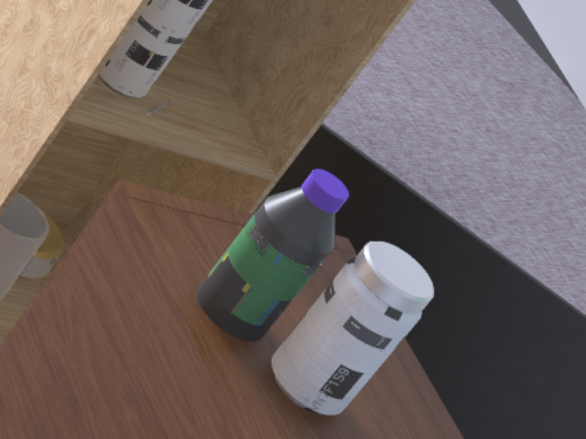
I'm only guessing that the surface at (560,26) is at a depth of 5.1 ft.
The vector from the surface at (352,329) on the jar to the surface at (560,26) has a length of 18.9 ft.
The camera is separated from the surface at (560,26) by 23 ft.
